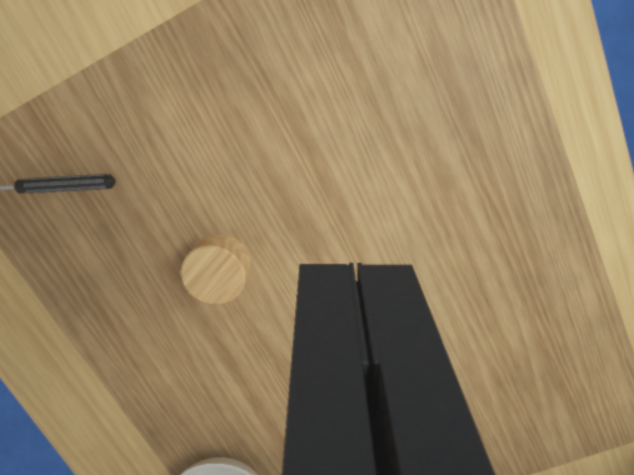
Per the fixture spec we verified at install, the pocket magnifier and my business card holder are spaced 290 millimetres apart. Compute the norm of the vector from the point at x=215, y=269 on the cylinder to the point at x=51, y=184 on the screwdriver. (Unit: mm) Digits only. 133
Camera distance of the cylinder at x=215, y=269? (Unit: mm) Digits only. 357
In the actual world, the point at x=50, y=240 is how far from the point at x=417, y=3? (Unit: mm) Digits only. 318
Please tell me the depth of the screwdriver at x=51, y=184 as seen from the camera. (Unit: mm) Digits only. 355
